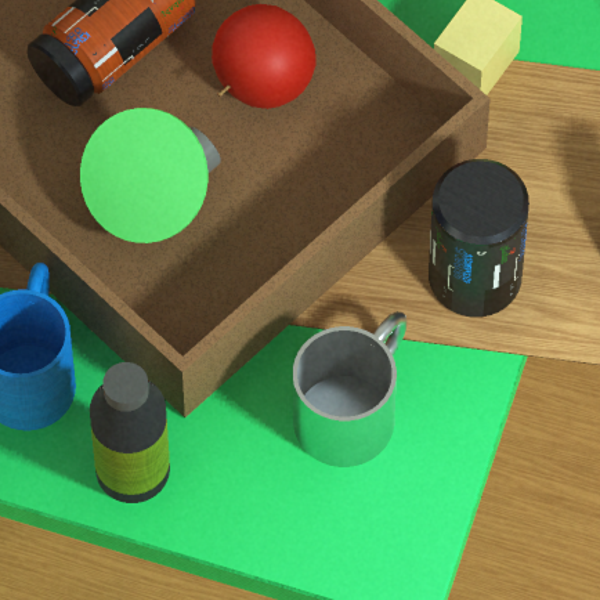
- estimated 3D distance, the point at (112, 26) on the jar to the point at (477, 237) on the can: 1.1 feet
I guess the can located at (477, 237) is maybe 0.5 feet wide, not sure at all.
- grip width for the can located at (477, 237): 0.2 feet
